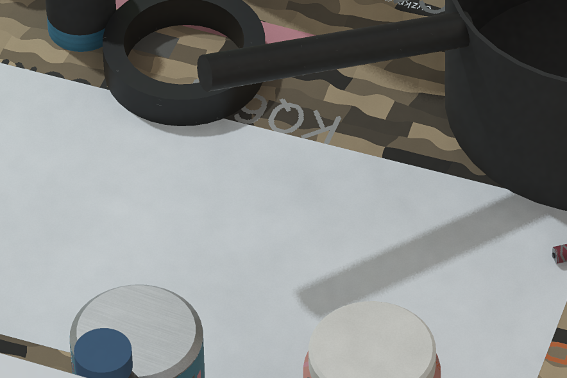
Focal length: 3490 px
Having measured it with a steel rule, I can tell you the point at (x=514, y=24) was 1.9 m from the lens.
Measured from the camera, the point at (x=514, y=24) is 1.9 m away.
